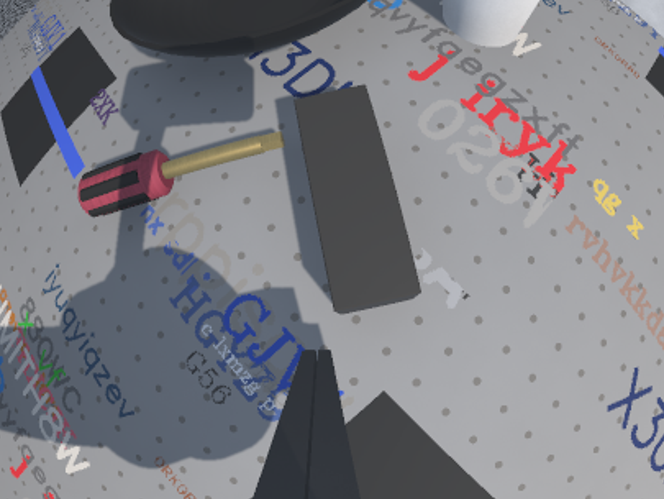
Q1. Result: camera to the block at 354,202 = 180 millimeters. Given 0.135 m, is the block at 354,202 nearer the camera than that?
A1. nope

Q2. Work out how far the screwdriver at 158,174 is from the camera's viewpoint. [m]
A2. 0.214

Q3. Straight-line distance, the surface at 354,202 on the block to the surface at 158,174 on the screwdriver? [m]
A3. 0.128

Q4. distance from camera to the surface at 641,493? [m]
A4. 0.158

